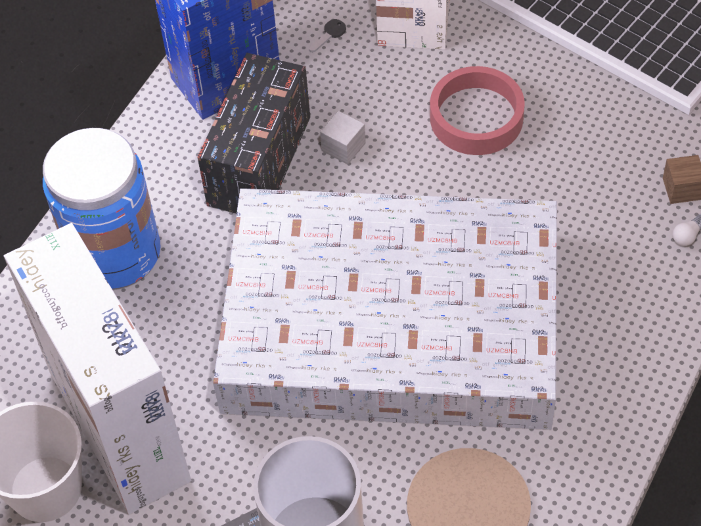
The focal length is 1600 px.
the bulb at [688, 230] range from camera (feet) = 4.8
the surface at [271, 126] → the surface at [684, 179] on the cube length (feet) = 1.3
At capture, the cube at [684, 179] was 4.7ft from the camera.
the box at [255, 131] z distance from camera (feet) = 4.7
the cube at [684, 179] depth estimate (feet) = 4.7
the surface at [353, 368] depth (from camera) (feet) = 4.3
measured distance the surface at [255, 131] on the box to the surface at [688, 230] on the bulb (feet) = 1.3
